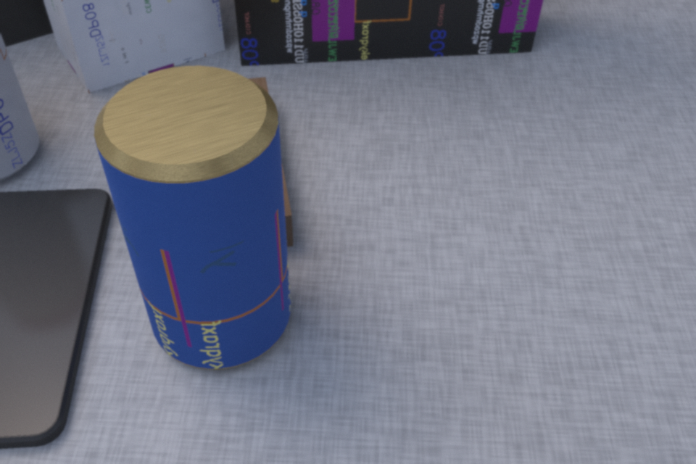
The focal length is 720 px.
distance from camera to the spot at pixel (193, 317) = 294 mm
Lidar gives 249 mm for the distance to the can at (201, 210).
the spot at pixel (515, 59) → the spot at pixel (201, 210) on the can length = 324 mm
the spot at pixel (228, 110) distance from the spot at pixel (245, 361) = 119 mm
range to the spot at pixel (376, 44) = 489 mm
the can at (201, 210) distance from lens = 249 mm
